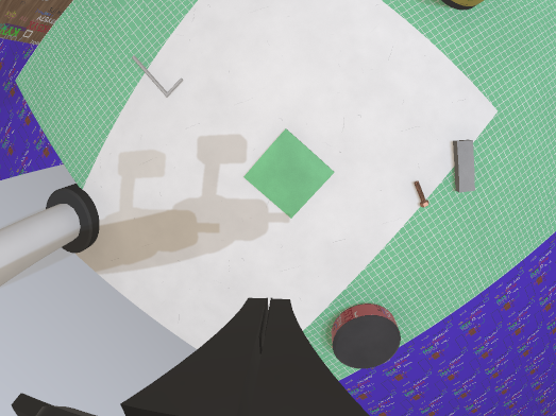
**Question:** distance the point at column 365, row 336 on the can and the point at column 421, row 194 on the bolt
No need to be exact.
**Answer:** About 18 cm

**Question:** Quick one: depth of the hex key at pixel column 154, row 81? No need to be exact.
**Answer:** About 33 cm

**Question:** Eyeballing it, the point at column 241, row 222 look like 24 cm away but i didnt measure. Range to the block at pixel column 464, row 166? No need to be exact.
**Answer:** About 31 cm

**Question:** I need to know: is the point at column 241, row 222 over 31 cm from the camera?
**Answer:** Yes

